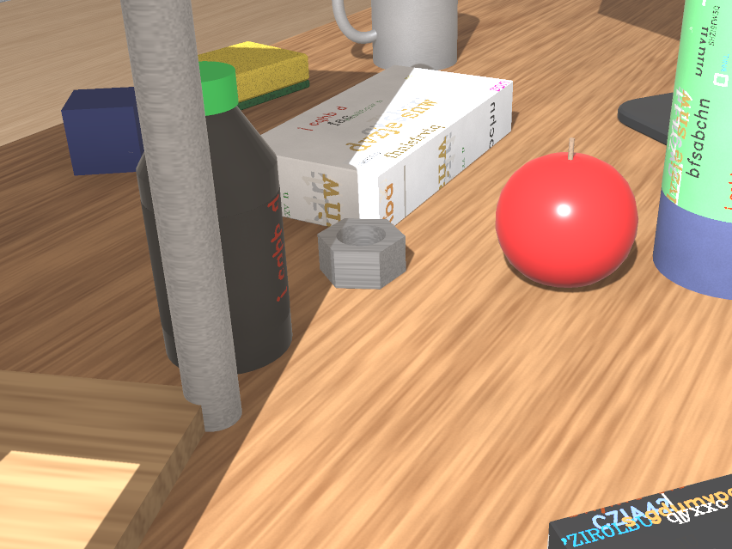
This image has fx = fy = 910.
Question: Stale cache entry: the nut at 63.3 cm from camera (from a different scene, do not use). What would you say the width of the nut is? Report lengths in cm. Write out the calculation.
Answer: Depth ~ 45.7 cm
Edge pixels: (319, 253), (405, 253)
Apparent size = 405 - 319 = 86 px
True size = depth * apparent size / focal length = 45.7 * 86 / 910 = 4.3 cm
